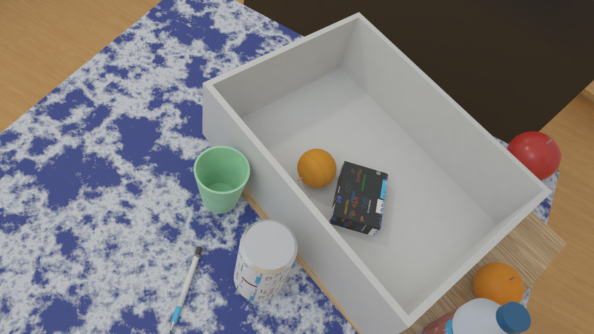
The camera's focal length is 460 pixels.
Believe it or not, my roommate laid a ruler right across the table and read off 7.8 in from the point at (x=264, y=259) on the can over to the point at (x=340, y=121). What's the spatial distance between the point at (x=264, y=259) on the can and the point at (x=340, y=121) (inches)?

7.8 in

